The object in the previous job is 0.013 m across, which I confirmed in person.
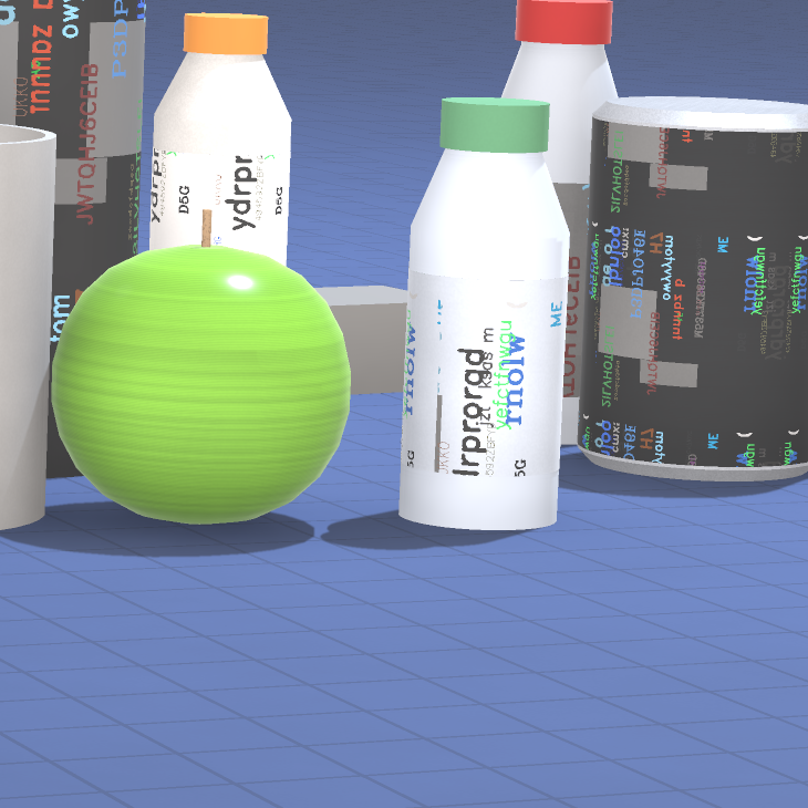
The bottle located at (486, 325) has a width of 0.04 m.
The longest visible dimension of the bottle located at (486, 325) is 0.12 m.
